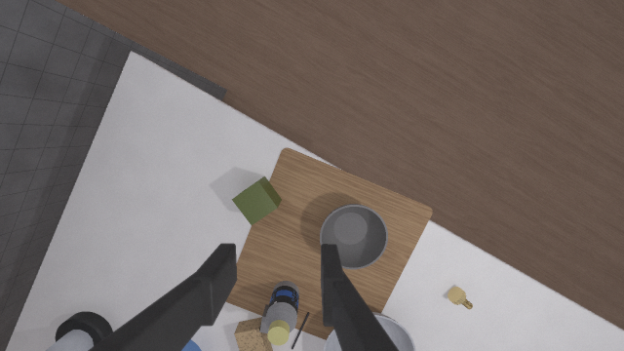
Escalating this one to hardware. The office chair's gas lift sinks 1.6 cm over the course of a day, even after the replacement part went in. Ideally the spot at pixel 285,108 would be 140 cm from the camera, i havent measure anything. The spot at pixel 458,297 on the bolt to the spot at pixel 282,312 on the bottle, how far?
Approximately 29.3 cm
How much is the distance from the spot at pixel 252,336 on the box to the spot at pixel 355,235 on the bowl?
Approximately 24.9 cm
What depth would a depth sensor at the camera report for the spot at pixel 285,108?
Approximately 107.1 cm
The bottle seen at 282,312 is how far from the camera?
Approximately 37.2 cm
